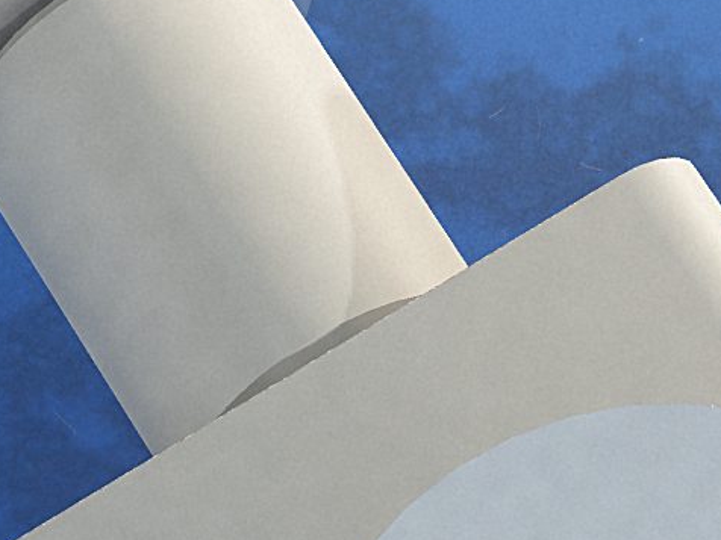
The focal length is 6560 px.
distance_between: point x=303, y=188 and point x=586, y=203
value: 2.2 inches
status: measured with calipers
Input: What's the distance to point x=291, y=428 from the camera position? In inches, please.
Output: The depth is 48.4 inches.
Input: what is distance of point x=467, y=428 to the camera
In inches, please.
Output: Depth: 48.2 inches.
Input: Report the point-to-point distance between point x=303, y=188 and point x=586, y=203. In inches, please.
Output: 2.2 inches, going by the figure you gave.
